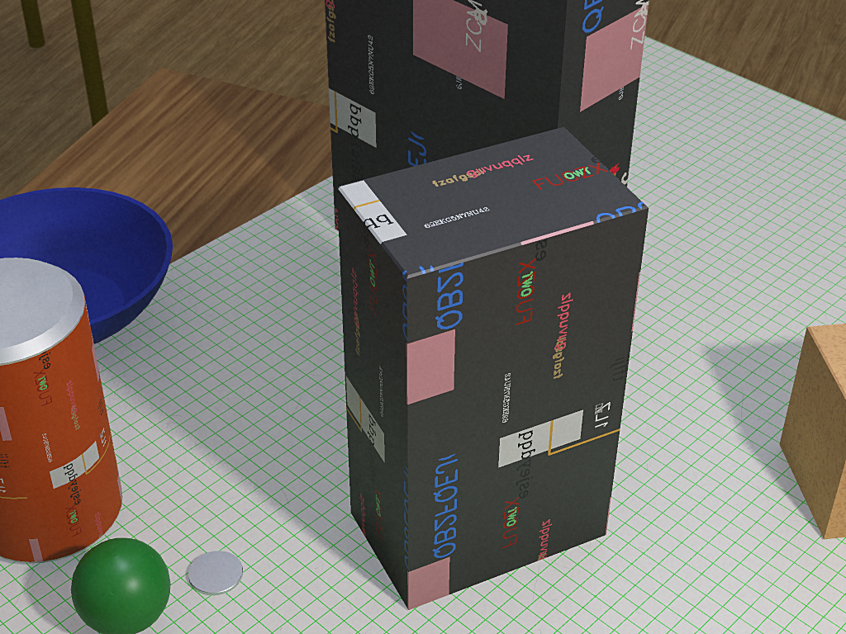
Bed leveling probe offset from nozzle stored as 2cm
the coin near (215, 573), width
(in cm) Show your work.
Depth ≈ 60.1 cm
Edges: (188, 572), (242, 572)
Size in the image = 242 - 188 = 54 px
Focal length ≈ 1400 px
Real size = depth · size in the image / focal length = 60.1 · 54 / 1400 = 2.3 cm
